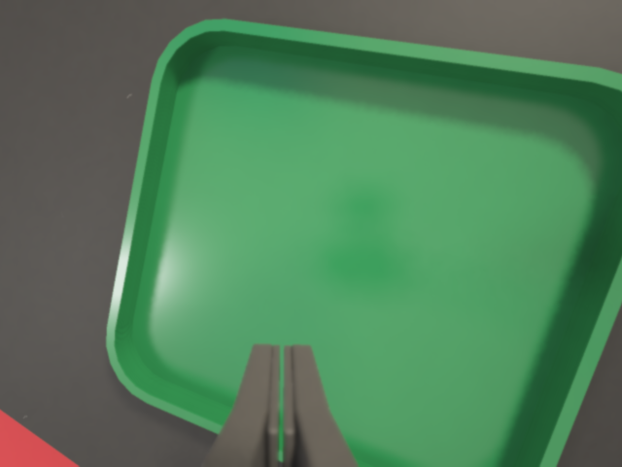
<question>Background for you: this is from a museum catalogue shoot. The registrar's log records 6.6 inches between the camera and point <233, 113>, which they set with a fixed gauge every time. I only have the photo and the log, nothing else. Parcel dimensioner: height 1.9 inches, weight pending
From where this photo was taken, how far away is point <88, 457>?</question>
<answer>7.9 inches.</answer>
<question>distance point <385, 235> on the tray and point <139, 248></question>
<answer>5 inches.</answer>
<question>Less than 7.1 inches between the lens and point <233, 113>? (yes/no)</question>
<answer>Yes.</answer>
